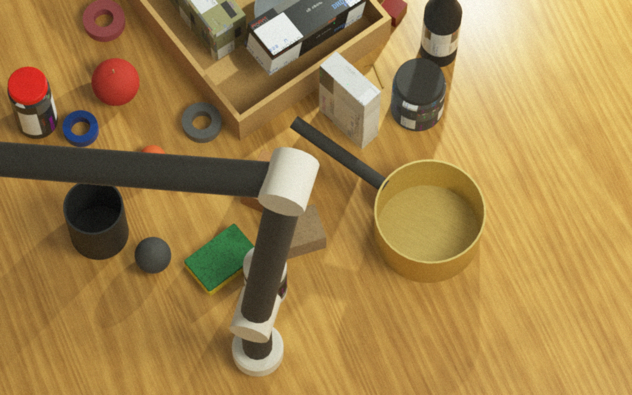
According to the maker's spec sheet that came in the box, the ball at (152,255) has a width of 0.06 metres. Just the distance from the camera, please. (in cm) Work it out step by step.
Physical size ≈ 6.0 cm (given)
Opposite edges: (134, 255), (171, 255)
Size in the image = 171 - 134 = 37 px
Focal length ≈ 2190 px
Distance from the camera = focal length × physical size / size in the image = 2190 × 6.0 / 37 = 355.1 cm
